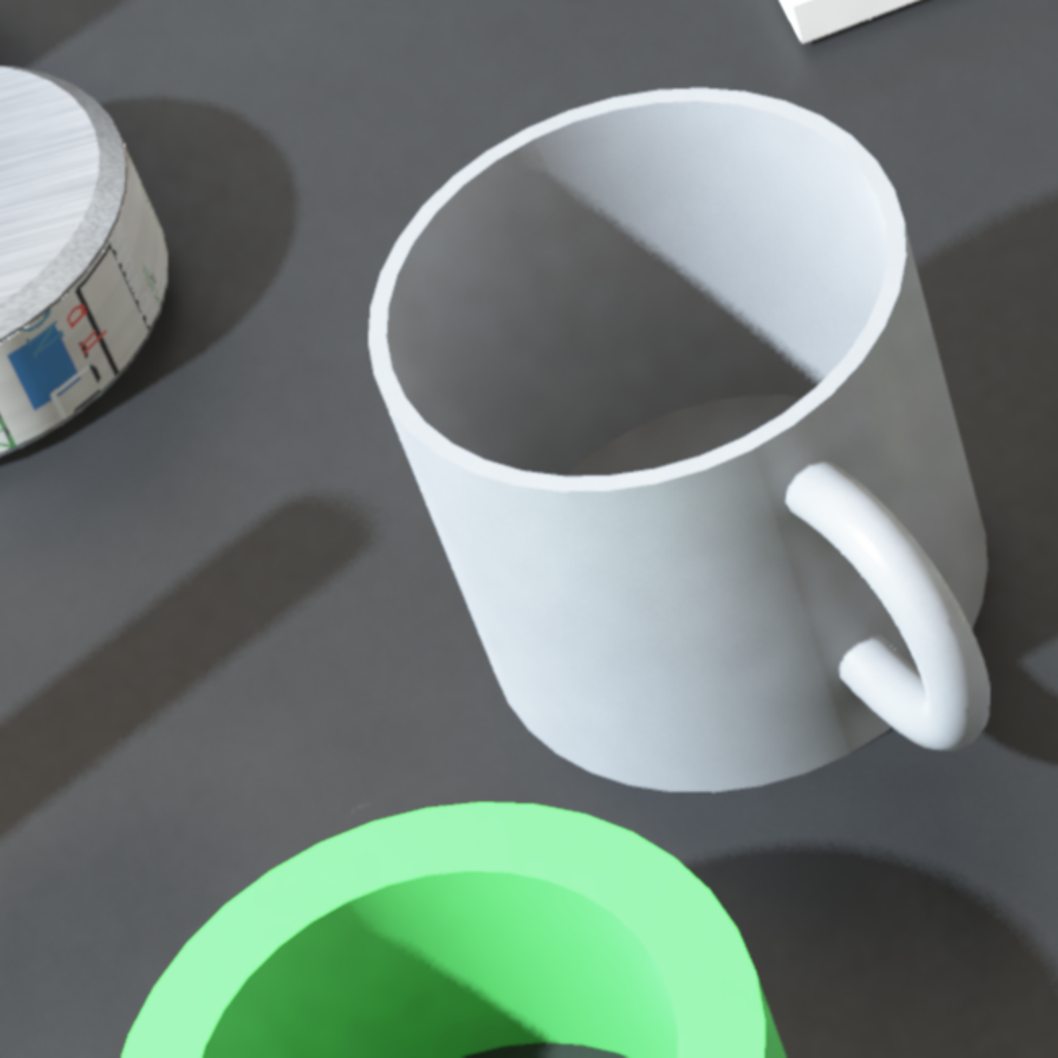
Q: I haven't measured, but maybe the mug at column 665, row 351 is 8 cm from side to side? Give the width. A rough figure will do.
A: About 9 cm
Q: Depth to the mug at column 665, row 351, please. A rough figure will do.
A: About 76 cm
